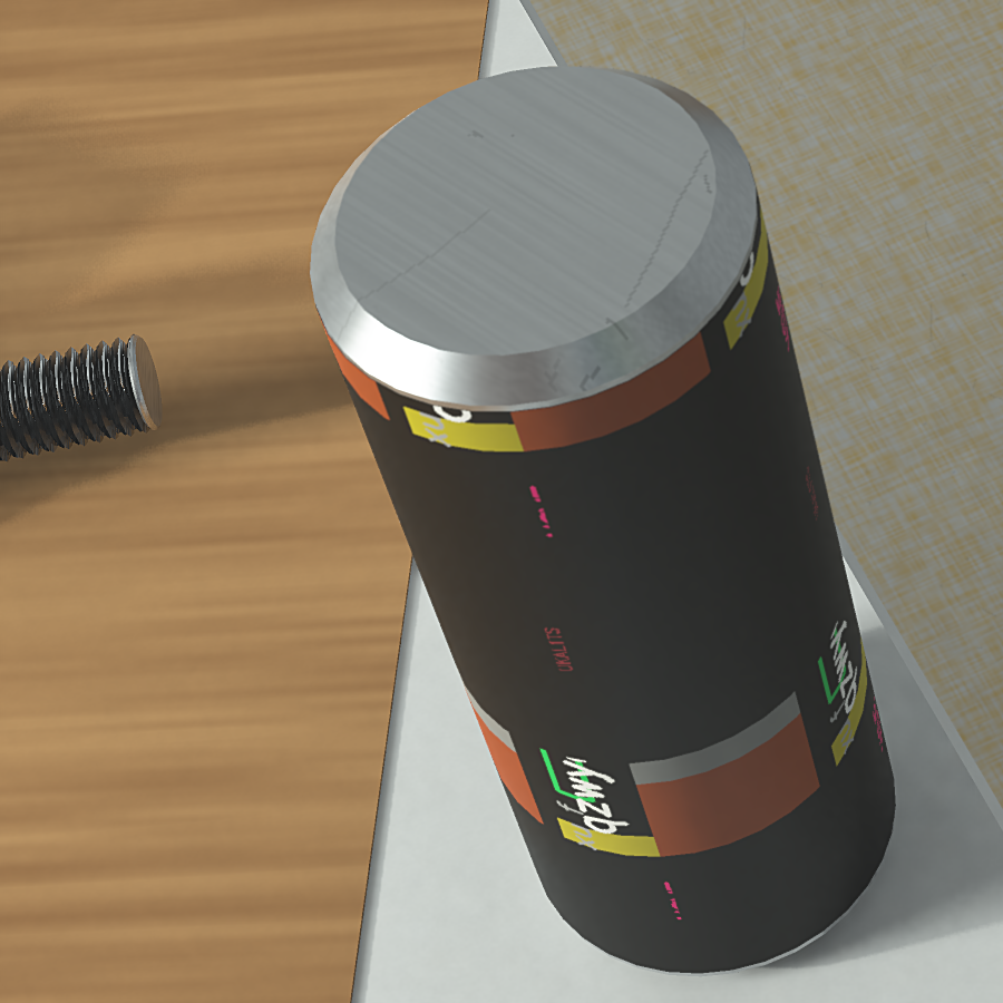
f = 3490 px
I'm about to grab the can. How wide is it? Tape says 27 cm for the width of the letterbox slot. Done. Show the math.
Distance ≈ 43.4 cm
Opposite edges: (429, 597), (816, 446)
Size in pixels = √((816 - 429)² + (597 - 446)²) = 415 px
Real size = distance × size in pixels / focal length = 43.4 × 415 / 3490 = 5.2 cm
